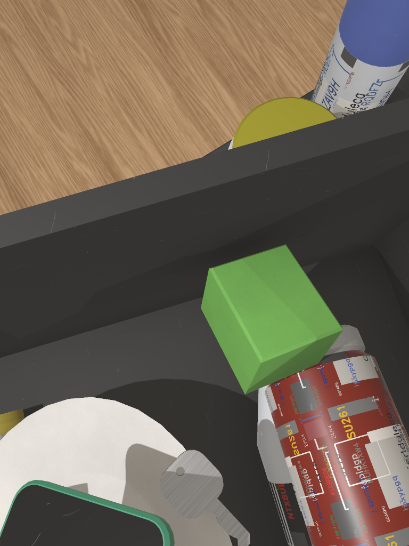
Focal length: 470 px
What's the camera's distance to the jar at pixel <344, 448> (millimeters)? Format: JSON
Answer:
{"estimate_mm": 225}
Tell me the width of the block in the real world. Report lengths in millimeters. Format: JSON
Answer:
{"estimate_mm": 56}
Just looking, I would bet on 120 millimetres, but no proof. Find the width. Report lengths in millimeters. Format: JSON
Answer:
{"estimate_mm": 56}
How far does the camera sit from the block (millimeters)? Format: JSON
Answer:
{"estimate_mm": 211}
